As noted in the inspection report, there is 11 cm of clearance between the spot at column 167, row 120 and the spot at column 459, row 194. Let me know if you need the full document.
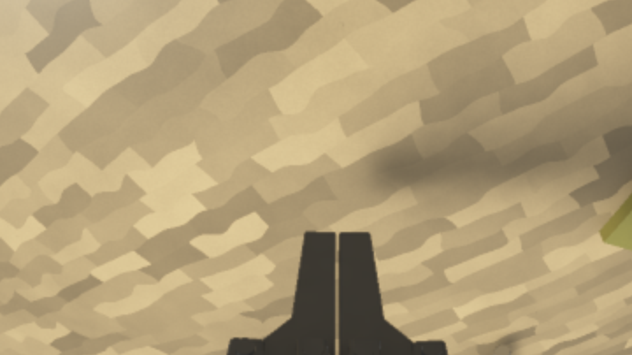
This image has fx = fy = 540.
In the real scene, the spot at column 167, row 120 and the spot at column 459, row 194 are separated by 11 cm, point to point.
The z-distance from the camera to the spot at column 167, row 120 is 18.2 cm.
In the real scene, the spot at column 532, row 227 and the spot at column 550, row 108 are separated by 5.9 cm, point to point.
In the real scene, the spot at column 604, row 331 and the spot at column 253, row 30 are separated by 24.6 cm, point to point.
